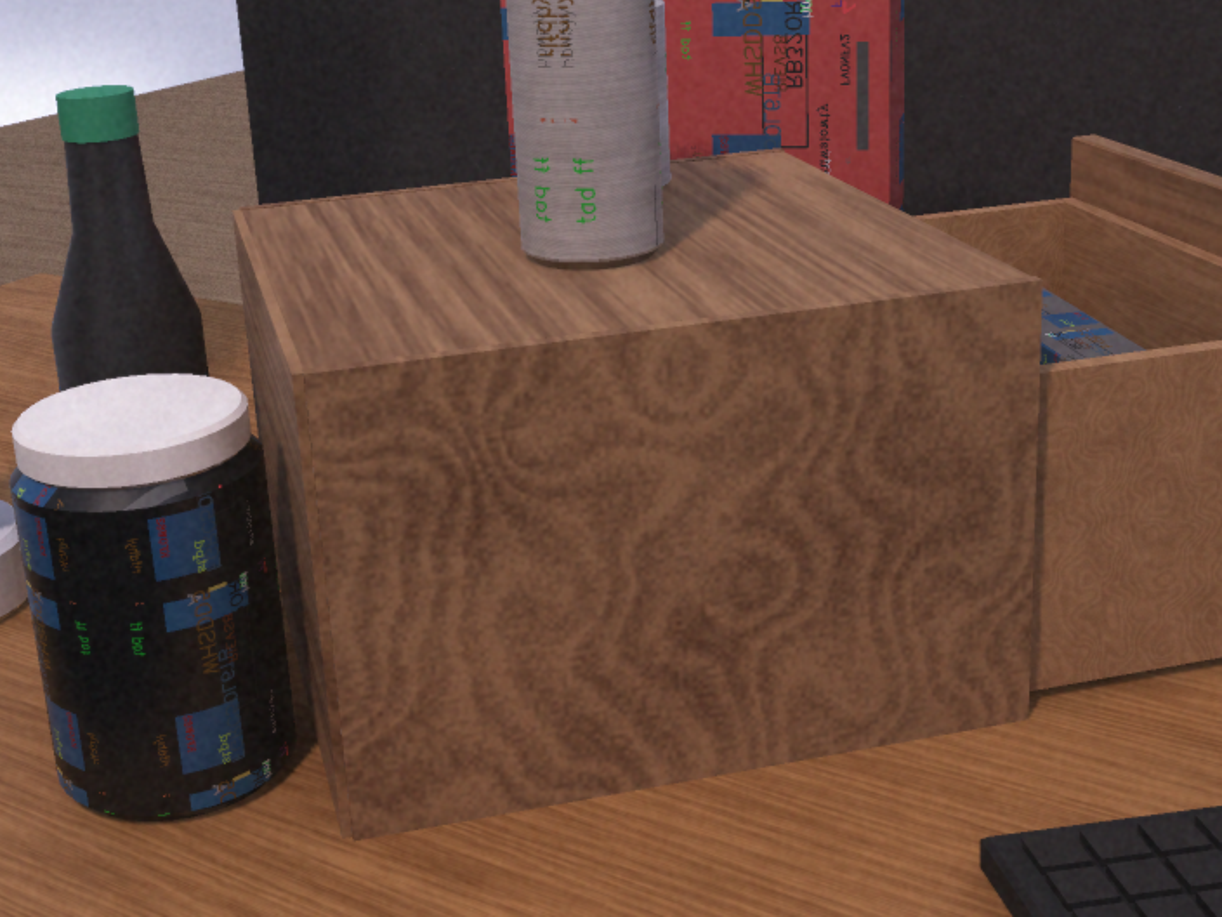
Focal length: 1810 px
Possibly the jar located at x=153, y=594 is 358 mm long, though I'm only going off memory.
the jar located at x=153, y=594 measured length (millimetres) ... 156
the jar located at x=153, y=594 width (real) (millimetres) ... 83
